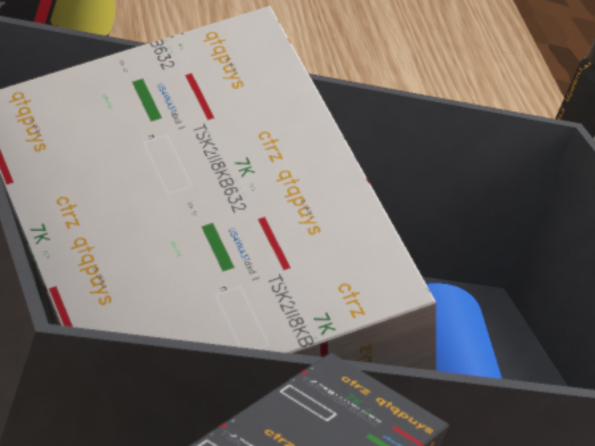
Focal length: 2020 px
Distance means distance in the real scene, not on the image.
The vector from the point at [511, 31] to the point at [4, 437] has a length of 0.937 m.
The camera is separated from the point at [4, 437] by 0.843 m.
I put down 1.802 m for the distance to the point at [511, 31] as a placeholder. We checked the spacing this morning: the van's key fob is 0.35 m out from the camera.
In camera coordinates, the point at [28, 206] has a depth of 0.958 m.
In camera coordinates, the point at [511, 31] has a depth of 1.694 m.
